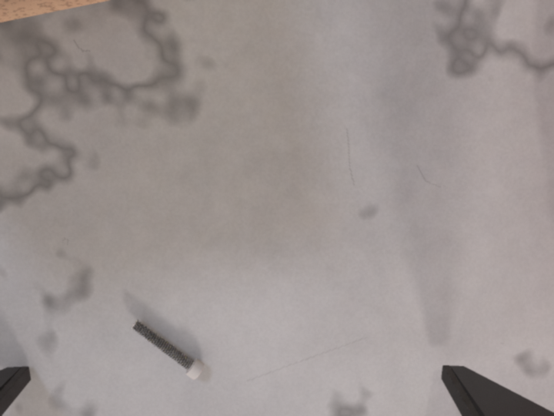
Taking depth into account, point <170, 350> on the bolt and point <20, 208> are 51 millimeters apart.
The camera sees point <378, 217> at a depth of 117 millimeters.
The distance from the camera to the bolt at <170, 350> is 117 millimeters.
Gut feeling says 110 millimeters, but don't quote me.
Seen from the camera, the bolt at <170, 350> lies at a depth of 117 millimeters.
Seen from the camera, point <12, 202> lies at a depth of 113 millimeters.
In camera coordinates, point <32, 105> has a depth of 110 millimeters.
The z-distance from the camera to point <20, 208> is 113 millimeters.
